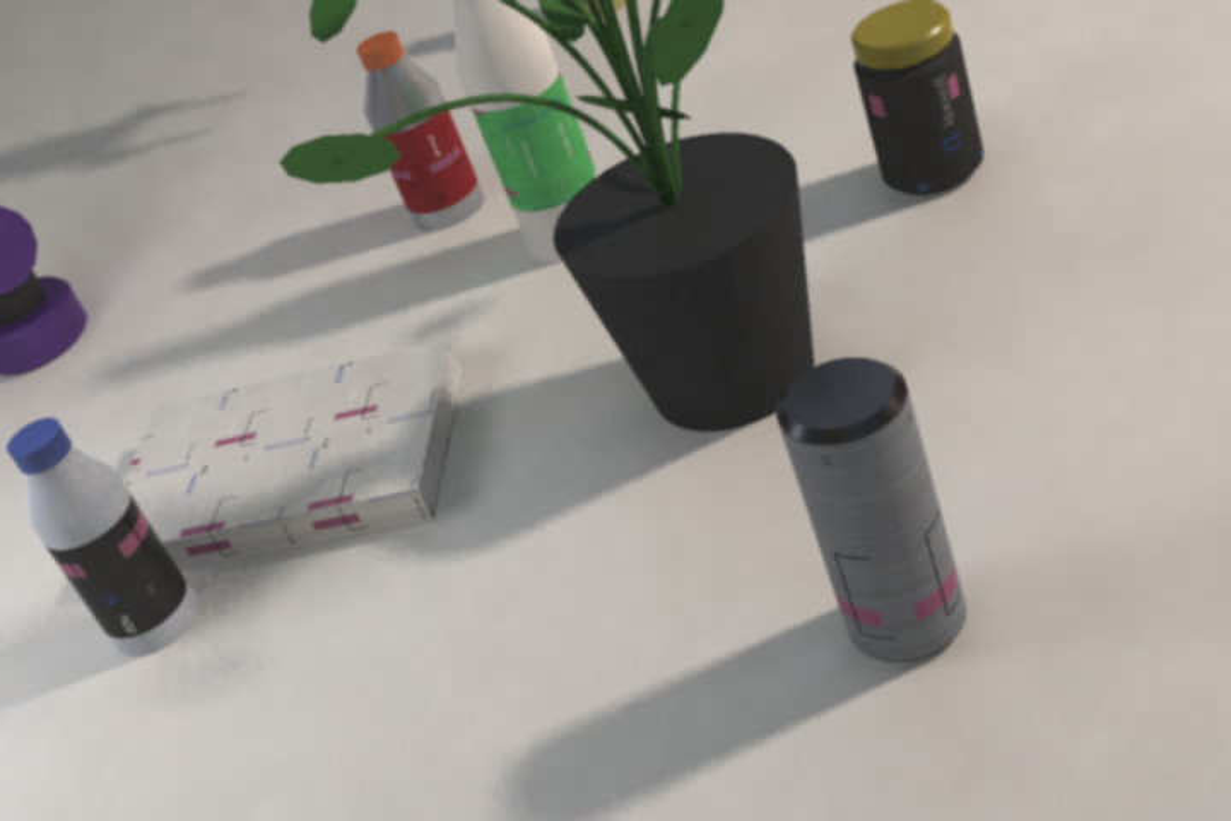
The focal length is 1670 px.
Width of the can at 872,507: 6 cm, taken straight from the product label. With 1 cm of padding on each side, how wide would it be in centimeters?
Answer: 8 cm
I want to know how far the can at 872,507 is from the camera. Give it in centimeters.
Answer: 79 cm
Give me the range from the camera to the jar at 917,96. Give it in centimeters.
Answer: 113 cm
